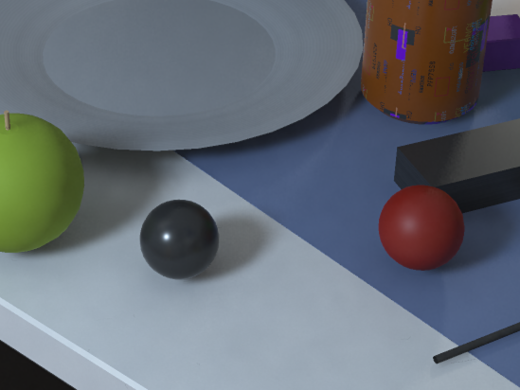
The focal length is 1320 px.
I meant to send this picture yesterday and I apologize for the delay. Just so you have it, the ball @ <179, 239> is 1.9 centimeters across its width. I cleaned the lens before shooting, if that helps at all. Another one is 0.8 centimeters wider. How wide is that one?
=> 2.7 centimeters
